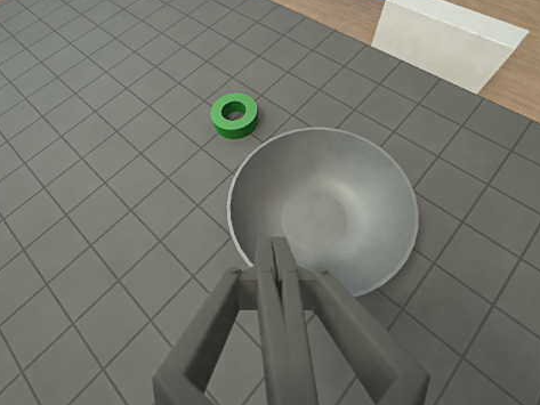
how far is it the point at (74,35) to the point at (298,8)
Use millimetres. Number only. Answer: 1592
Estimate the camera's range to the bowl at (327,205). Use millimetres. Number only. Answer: 283
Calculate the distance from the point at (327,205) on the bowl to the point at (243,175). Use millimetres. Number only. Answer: 97
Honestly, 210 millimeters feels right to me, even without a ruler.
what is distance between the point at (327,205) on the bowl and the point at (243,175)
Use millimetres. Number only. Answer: 97
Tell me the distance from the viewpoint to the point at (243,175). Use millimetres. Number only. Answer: 258
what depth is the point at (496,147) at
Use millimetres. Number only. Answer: 306
